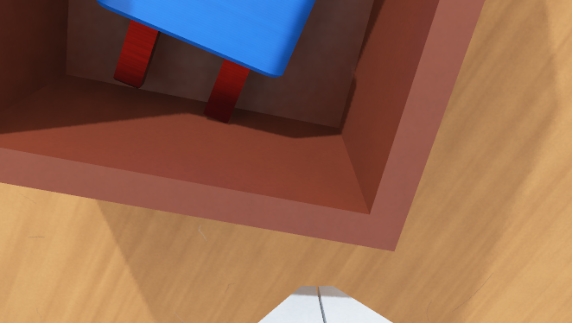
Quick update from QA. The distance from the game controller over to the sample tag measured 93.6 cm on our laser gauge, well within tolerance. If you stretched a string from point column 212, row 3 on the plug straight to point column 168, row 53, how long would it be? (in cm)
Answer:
3.2
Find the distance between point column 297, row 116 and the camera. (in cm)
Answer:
12.7
